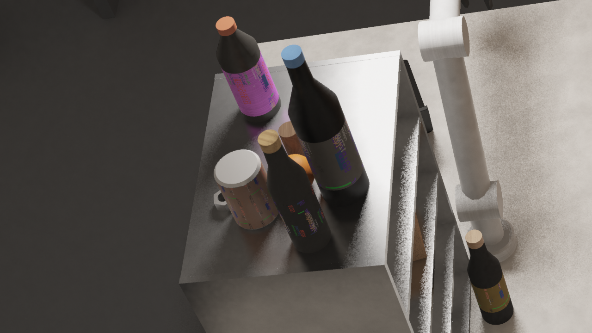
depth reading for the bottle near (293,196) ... 2.3 m.
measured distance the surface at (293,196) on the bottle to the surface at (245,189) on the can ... 0.1 m.
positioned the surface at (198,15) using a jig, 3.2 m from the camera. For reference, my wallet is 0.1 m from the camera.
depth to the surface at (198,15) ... 3.2 m.
